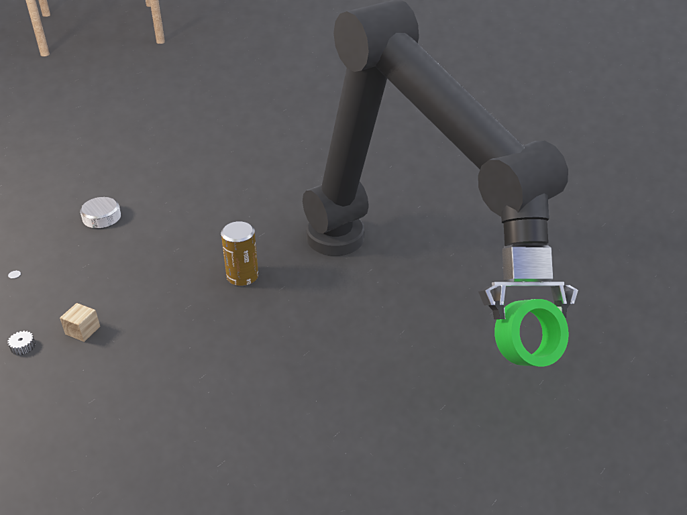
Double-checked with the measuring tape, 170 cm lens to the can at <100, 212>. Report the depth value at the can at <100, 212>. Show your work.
Distance ≈ 170.0 cm (your figure)
No estimate is needed, so the answer is 170.0 cm.
